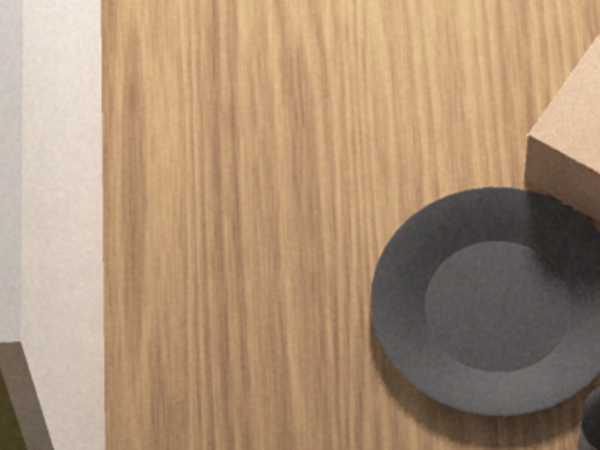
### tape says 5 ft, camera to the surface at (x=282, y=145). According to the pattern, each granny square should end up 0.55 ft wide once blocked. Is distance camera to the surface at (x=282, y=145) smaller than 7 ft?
yes

